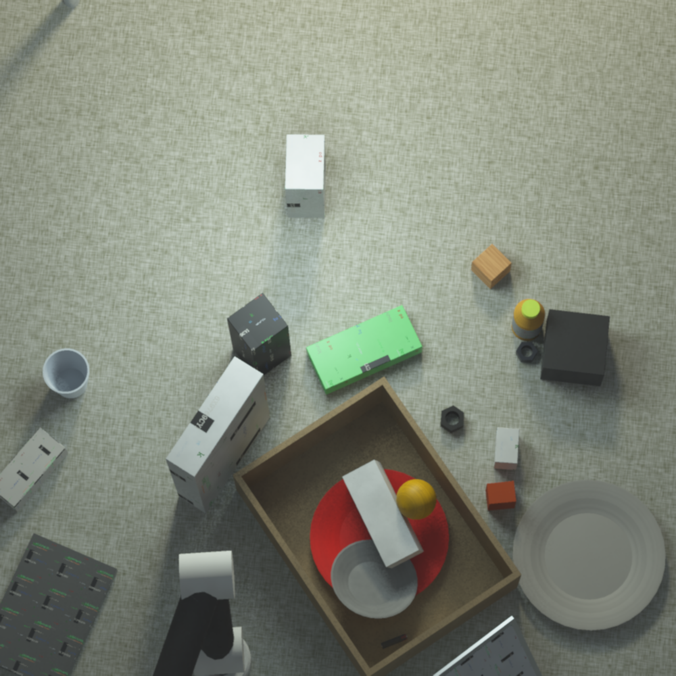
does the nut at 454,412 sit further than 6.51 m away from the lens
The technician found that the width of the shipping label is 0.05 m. No.
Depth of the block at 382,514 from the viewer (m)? Roughly 4.16 m.
